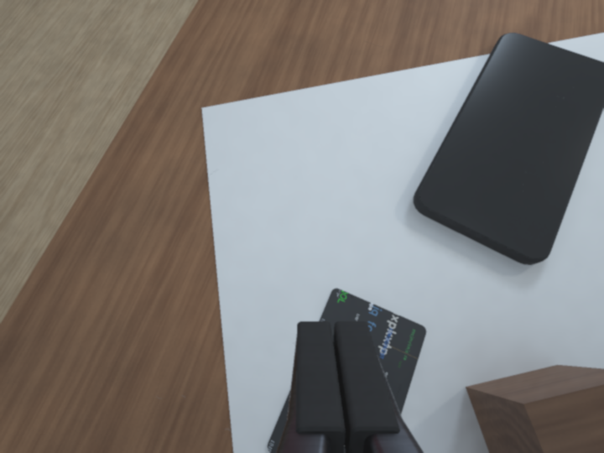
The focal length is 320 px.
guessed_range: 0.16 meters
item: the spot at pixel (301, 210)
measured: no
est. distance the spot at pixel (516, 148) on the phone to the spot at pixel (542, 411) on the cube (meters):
0.147
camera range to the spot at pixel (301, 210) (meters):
0.196
